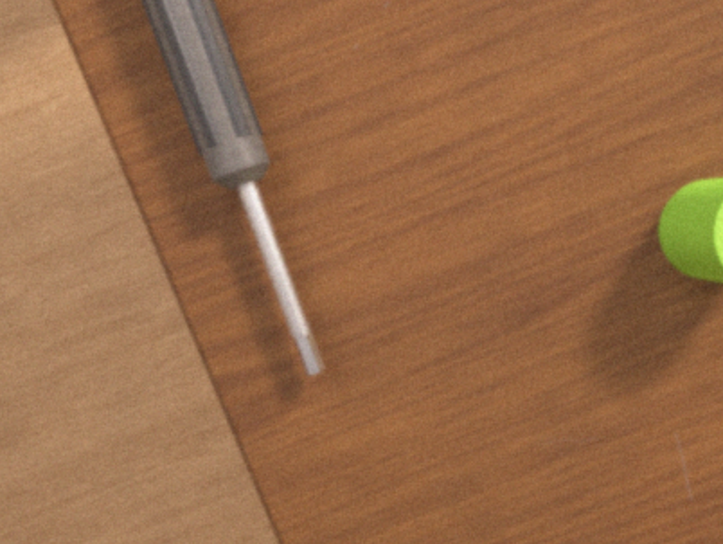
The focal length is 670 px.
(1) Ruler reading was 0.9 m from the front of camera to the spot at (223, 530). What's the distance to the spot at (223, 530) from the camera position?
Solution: 0.9 m
